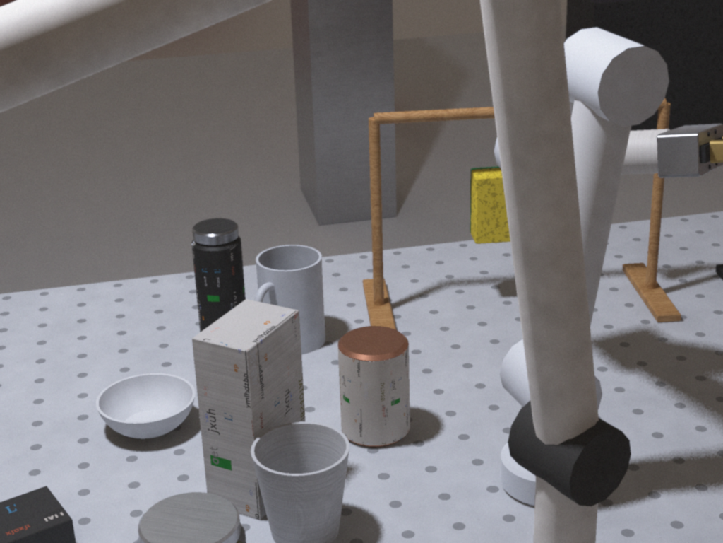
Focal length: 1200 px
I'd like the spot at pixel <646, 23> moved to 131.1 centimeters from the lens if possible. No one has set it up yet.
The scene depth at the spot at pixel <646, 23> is 417 centimeters.
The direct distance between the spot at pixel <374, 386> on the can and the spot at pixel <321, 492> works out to 18.2 centimeters.
